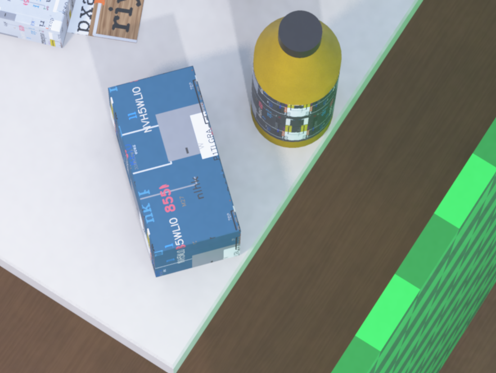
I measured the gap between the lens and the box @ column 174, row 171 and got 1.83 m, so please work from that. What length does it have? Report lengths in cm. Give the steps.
Distance from the camera ≈ 183.0 cm (from the question)
Edge pixels: (149, 77), (201, 264)
Size in pixels = √((201 − 149)² + (264 − 77)²) = 194 px
Focal length ≈ 2530 px
True size = distance from the camera × size in pixels / focal length = 183.0 × 194 / 2530 = 14.0 cm
